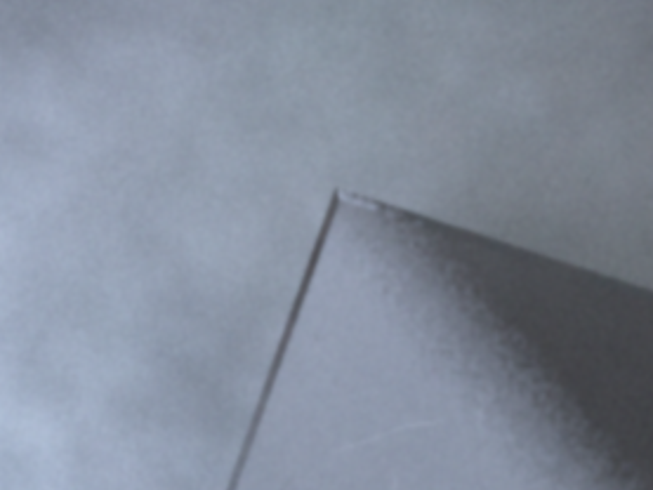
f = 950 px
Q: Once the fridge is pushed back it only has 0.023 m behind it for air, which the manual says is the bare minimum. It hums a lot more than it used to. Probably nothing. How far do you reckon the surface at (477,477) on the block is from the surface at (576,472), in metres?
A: They're about 0.008 m apart.
